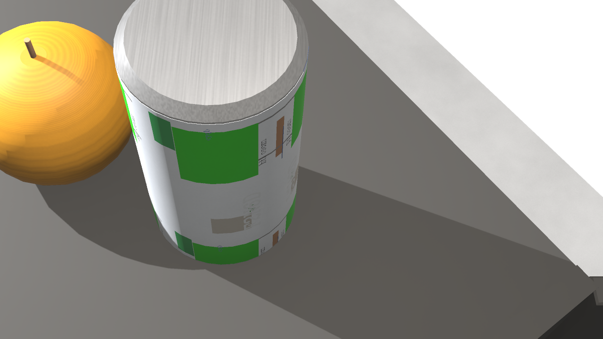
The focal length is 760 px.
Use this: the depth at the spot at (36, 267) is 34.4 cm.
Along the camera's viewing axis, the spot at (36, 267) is 34.4 cm out.
